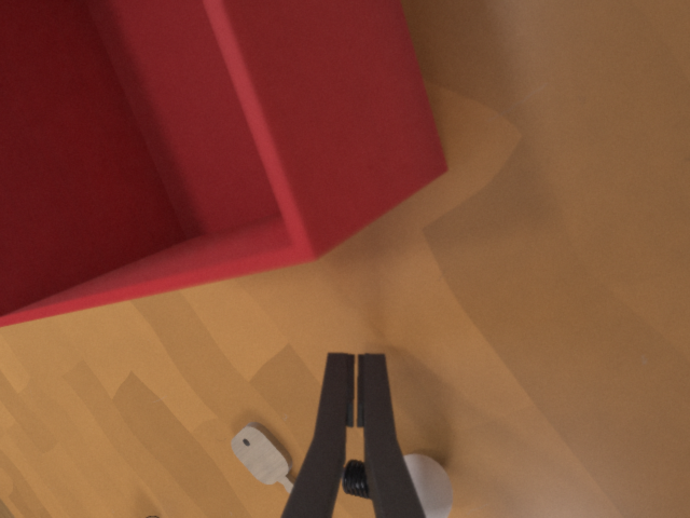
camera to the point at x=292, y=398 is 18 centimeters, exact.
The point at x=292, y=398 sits 18 centimeters from the camera.
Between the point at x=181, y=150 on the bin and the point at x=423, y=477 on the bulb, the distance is 13.7 centimeters.
